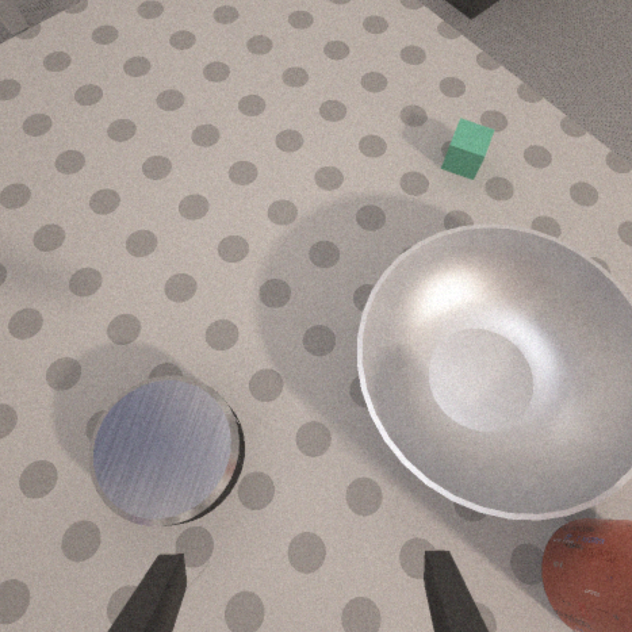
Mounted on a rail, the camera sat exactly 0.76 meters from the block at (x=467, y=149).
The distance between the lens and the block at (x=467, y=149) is 0.76 meters.
